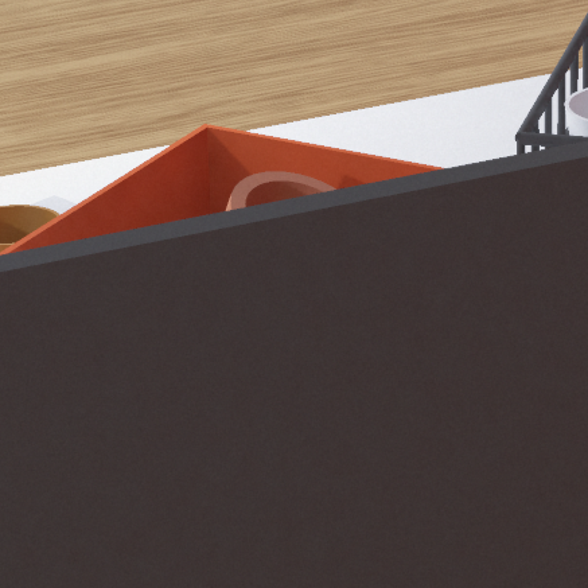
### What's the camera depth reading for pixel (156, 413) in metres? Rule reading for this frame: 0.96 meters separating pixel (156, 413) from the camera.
0.96 meters.

